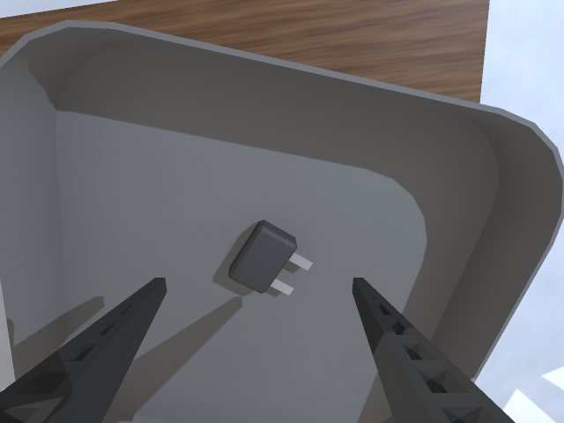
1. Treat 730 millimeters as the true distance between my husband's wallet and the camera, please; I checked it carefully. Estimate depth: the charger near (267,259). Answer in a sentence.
Relative to the camera, the charger near (267,259) sits at a depth of 182 millimeters.
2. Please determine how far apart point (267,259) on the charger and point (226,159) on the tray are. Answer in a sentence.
Point (267,259) on the charger and point (226,159) on the tray are 64 millimeters apart.
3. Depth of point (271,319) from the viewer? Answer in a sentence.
The distance between the lens and point (271,319) is 216 millimeters.
